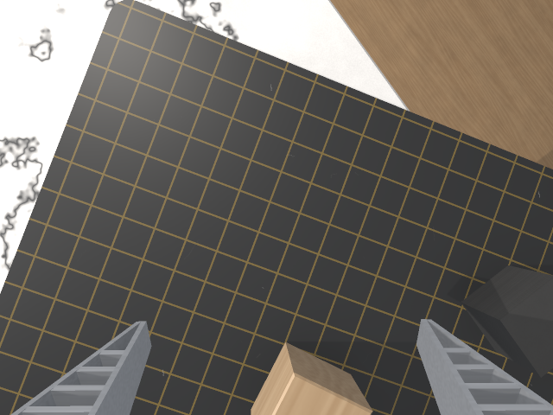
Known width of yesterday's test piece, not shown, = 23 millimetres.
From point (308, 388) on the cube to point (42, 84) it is 222 millimetres.
